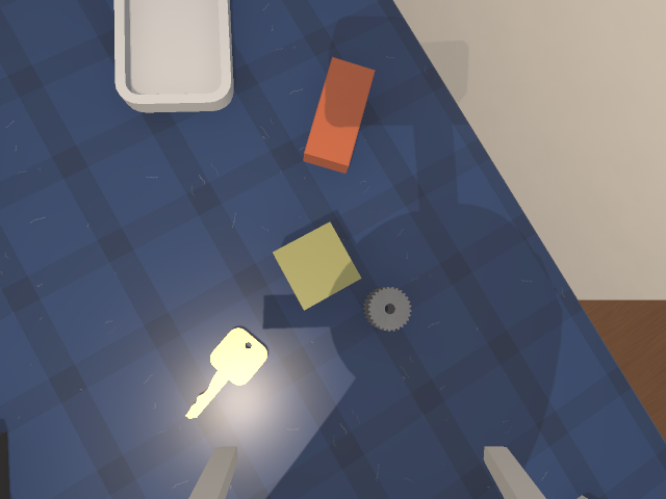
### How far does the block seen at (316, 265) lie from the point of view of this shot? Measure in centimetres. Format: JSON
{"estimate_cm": 21.9}

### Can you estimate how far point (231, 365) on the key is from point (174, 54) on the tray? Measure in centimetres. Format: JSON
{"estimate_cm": 19.9}

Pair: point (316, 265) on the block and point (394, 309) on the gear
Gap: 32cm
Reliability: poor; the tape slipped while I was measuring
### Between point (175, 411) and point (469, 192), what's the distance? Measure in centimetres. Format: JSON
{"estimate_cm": 22.9}

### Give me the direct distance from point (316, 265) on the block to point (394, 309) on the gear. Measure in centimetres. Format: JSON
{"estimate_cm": 5.6}

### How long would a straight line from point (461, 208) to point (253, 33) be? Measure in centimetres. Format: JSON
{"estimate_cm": 18.1}

